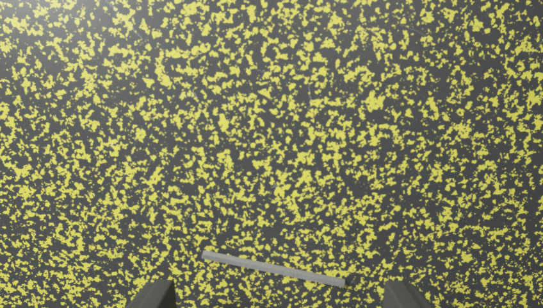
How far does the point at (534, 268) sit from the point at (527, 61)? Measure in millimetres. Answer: 95 mm
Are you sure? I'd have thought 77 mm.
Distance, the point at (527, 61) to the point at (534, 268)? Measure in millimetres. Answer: 95 mm
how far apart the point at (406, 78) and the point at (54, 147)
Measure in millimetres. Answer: 154 mm
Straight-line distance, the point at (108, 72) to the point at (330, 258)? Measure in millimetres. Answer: 127 mm
